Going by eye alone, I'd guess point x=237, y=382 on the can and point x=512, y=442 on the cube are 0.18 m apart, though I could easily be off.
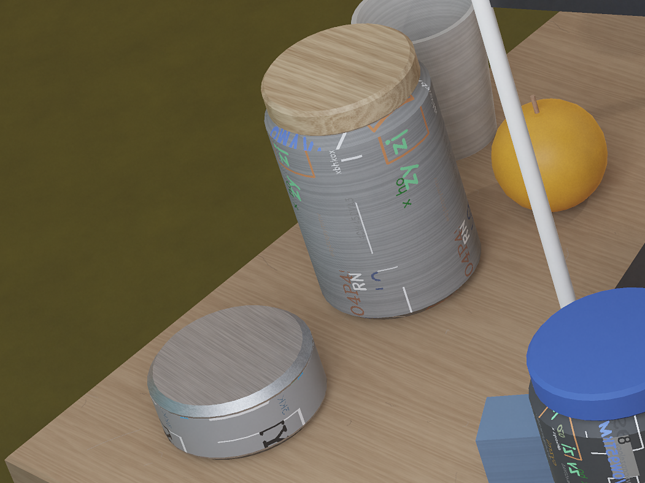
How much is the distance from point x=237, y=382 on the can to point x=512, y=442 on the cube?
0.16 m
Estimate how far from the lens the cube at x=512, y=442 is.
1.51 m
